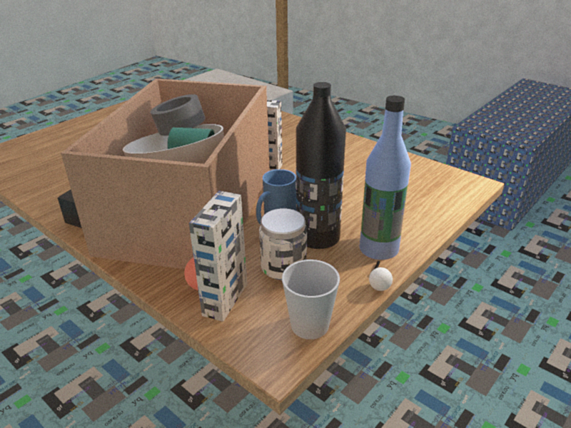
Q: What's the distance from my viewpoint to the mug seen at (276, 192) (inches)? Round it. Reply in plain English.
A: In camera coordinates, the mug seen at (276, 192) has a depth of 39 in.
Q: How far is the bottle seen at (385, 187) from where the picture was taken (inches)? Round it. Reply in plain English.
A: The depth of the bottle seen at (385, 187) is 35 in.
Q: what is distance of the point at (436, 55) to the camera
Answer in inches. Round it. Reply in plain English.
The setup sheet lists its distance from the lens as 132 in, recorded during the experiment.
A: Measured from the camera, the point at (436, 55) is 132 in away.
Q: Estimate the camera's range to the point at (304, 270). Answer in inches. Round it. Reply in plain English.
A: The distance from the camera to the point at (304, 270) is 32 in.
